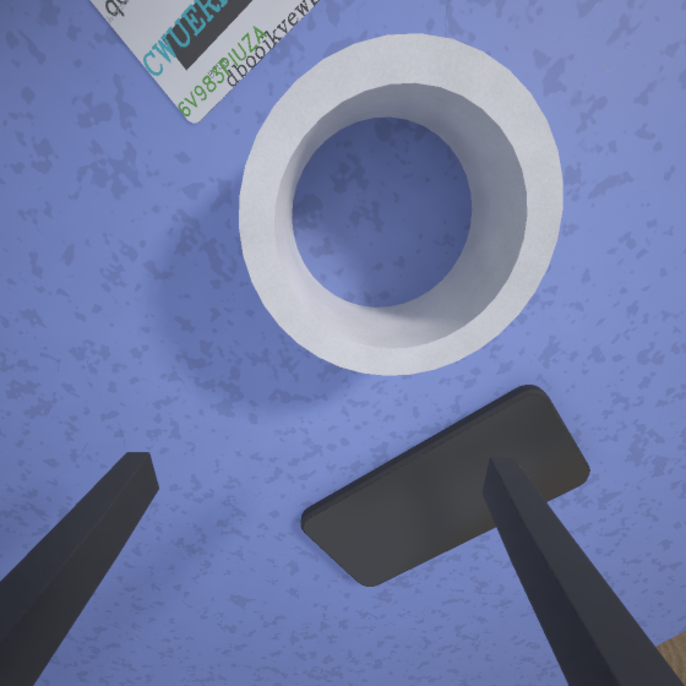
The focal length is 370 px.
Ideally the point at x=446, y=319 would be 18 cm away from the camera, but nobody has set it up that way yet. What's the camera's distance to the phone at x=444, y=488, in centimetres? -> Relative to the camera, the phone at x=444, y=488 sits at a depth of 20.1 cm.
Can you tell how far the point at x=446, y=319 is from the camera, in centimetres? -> The camera depth at the point at x=446, y=319 is 13.4 cm.
